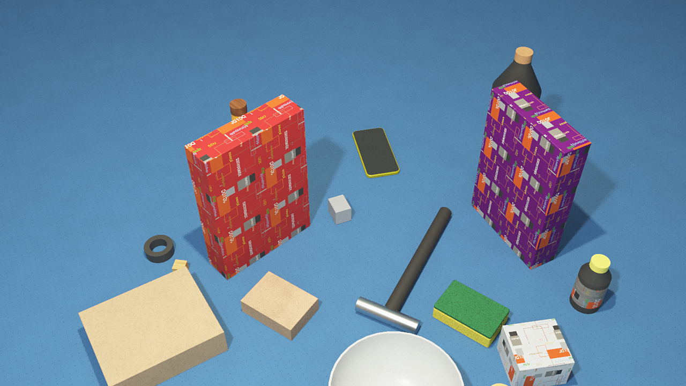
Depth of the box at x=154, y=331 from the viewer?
111.3 cm
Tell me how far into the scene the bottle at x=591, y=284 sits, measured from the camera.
114.6 cm
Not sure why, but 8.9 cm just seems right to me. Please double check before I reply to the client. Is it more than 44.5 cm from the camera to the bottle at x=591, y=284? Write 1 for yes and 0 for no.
1
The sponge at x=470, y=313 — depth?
116 cm
